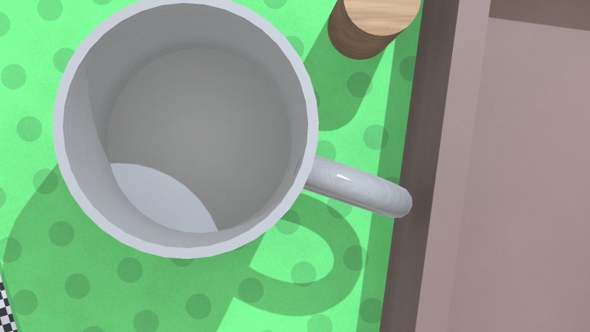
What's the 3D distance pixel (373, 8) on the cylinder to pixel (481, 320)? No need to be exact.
about 0.13 m

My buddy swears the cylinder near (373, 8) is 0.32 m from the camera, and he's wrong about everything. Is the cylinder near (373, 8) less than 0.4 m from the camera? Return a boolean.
true

